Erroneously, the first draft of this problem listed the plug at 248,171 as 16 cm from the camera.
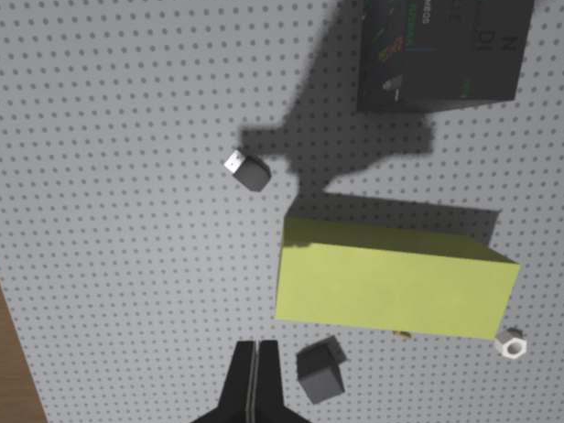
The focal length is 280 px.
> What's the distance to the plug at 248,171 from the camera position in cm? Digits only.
20.6
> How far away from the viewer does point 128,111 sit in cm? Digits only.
20.3
